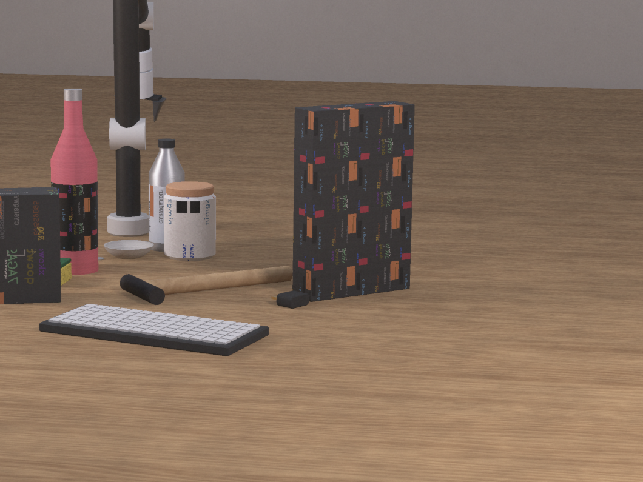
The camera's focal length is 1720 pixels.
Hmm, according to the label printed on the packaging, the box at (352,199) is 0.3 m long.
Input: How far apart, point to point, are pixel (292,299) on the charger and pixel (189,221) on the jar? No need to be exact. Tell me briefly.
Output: Straight line: 0.4 m.
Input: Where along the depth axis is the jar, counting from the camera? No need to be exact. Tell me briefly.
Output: That's 2.9 m.
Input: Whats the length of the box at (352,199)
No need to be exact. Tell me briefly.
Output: I'll go with the given 0.3 m.
